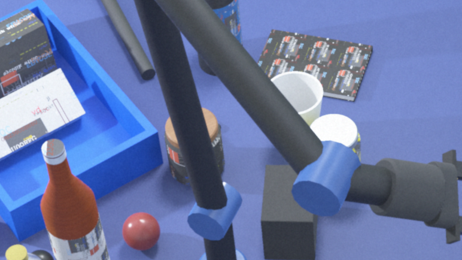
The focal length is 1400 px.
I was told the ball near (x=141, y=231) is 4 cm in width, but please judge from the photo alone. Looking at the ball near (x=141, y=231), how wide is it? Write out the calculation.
Depth ≈ 206.9 cm
Endpoints: (122, 231), (160, 231)
Apparent size = 160 - 122 = 38 px
True size = depth × apparent size / focal length = 206.9 × 38 / 1400 = 5.6 cm
